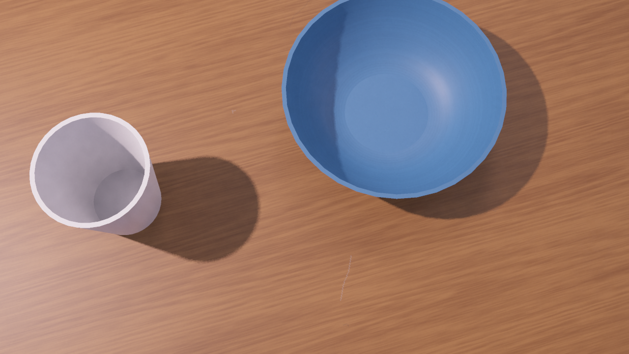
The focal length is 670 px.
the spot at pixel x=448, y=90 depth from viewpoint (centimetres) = 50.7
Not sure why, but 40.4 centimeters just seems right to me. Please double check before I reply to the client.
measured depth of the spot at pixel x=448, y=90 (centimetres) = 50.7
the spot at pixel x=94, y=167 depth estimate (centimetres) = 47.4
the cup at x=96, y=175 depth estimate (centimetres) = 48.2
